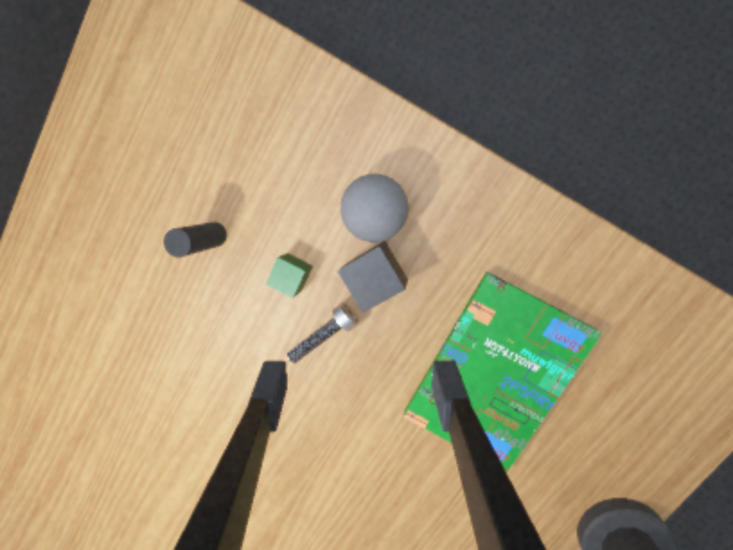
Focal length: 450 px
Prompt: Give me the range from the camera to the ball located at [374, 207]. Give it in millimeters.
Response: 402 millimeters

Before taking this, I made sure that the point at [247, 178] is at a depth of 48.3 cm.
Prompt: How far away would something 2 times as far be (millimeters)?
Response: 966 millimeters

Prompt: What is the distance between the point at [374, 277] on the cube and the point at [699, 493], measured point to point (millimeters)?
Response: 1155 millimeters

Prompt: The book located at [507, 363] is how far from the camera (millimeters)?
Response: 464 millimeters

